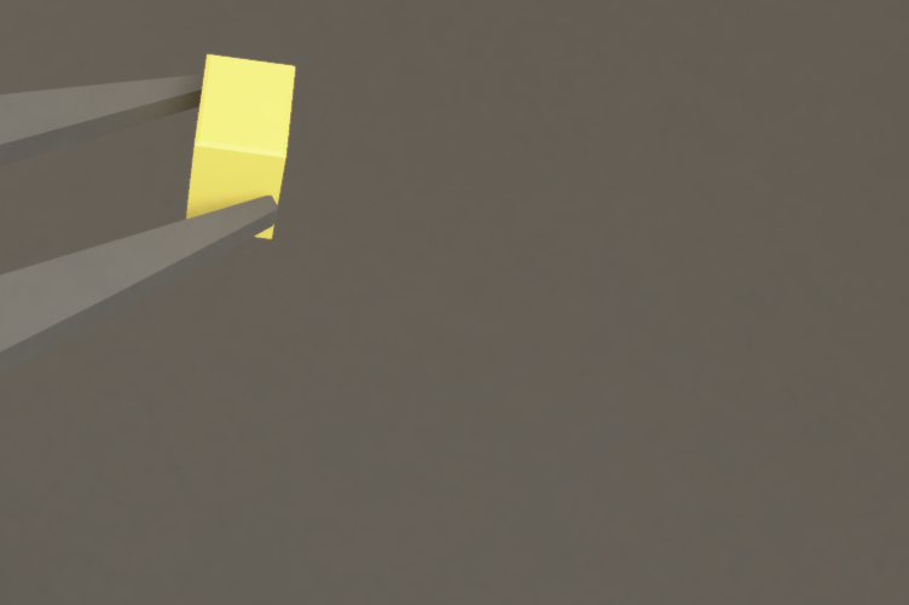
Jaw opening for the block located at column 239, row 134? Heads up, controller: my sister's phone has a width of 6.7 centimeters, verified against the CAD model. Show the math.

Depth ≈ 61.5 cm
Endpoints: (196, 136), (285, 147)
Span in pixels = √((285 − 196)² + (147 − 136)²) = 90 px
Focal length ≈ 1980 px
Physical span = depth × span in pixels / focal length = 61.5 × 90 / 1980 = 2.8 cm
